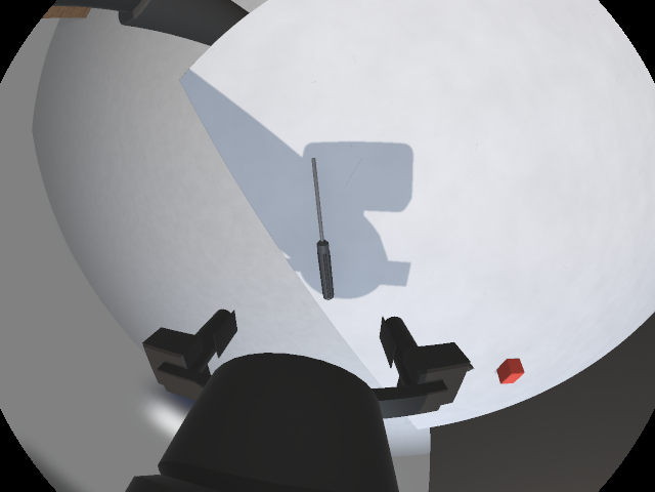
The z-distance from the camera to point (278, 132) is 15.8 cm.
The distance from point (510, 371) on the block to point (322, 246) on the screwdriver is 30.8 cm.
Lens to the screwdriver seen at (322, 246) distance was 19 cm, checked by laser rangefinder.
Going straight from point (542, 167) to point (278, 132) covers 22.5 cm.
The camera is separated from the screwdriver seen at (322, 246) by 19 cm.
